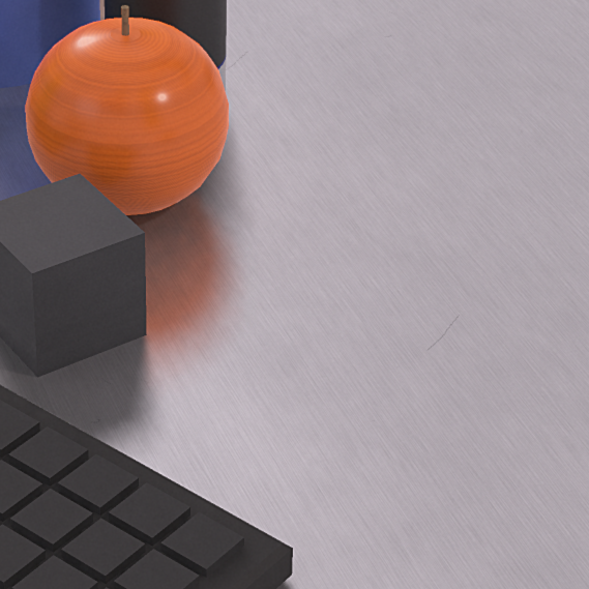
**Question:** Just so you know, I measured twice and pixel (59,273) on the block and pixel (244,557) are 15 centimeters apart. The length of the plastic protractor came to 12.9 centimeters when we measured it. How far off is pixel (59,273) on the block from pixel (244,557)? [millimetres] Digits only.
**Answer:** 150

